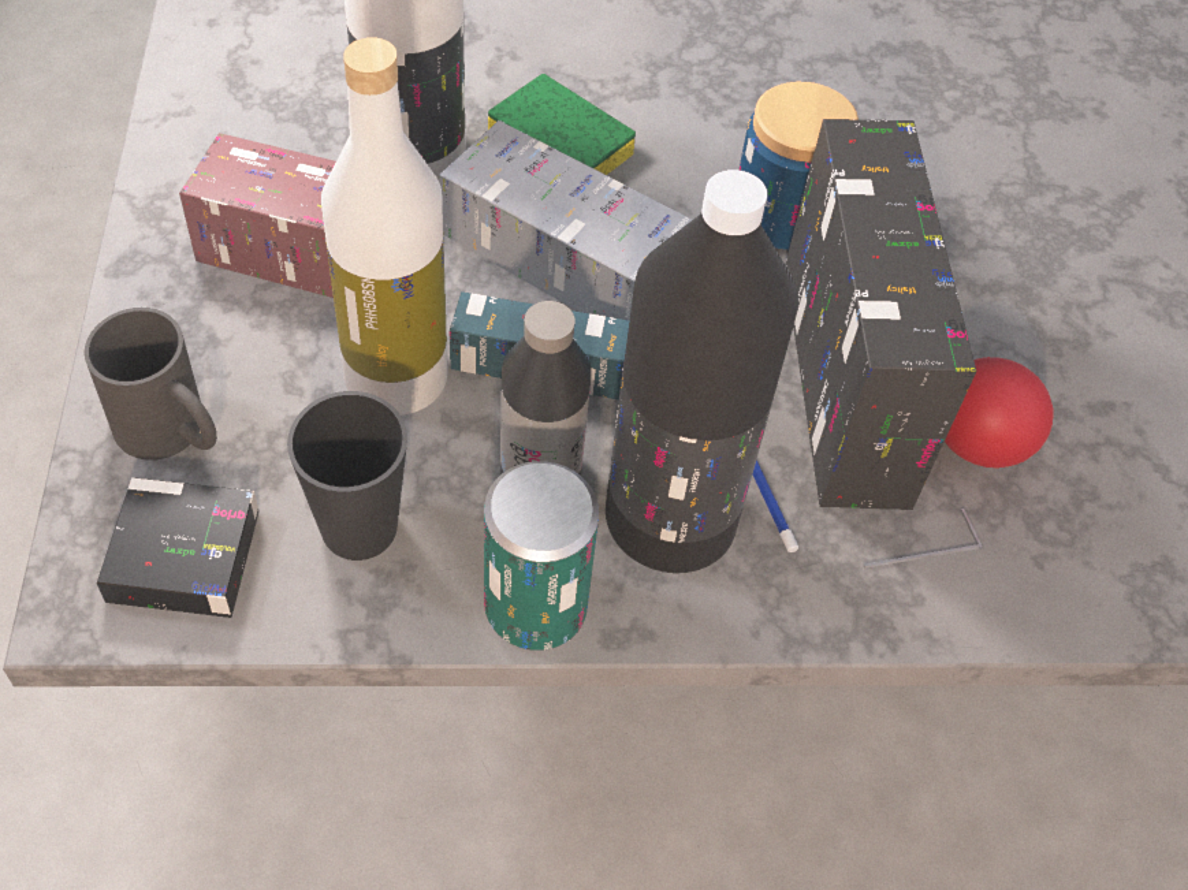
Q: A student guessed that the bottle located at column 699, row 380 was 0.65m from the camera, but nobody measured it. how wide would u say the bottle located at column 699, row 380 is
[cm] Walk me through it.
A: Distance from the camera ≈ 75.2 cm
Edges: (625, 361), (777, 381)
Size in pixels = sqrt((777 - 625)^2 + (381 - 361)^2) = 153 px
Focal length ≈ 1360 px
Actual size = distance from the camera * size in pixels / focal length = 75.2 * 153 / 1360 = 8.5 cm
